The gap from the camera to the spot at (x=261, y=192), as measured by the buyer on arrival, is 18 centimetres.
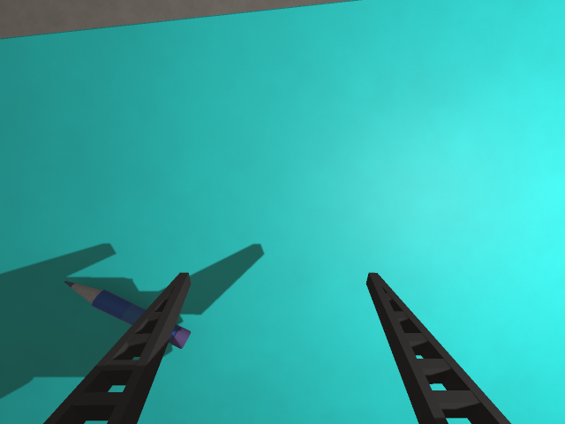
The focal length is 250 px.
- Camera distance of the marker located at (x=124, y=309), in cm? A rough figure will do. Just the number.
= 18
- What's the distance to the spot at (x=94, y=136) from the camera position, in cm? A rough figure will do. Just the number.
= 17
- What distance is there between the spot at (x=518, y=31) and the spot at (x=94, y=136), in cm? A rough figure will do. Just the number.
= 30
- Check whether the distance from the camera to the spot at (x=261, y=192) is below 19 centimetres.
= yes
